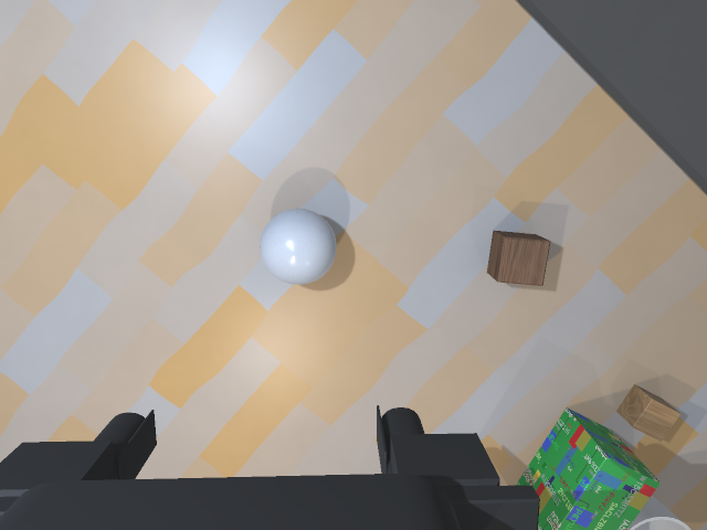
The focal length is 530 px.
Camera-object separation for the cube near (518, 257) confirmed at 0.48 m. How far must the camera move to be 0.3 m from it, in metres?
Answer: 0.18 m
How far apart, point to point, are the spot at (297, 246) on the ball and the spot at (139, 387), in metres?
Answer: 0.246 m
